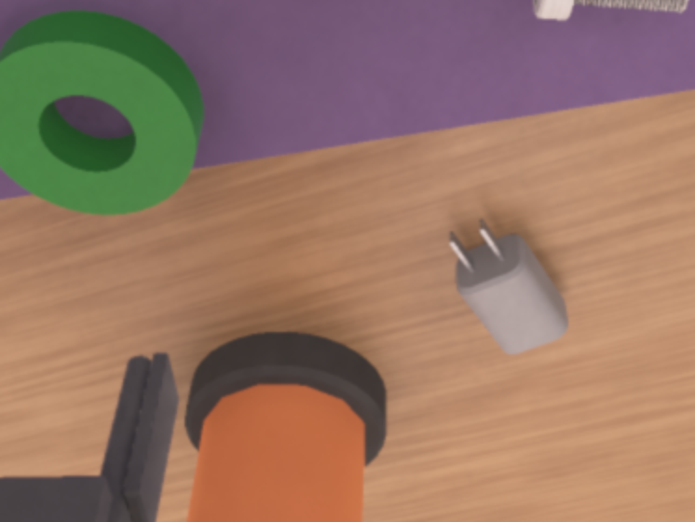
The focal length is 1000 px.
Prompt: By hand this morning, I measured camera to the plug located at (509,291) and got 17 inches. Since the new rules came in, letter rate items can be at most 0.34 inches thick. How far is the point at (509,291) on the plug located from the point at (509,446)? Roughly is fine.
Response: ~6 inches

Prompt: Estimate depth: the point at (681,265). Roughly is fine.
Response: ~18 inches

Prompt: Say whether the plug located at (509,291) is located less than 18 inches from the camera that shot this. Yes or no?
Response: yes

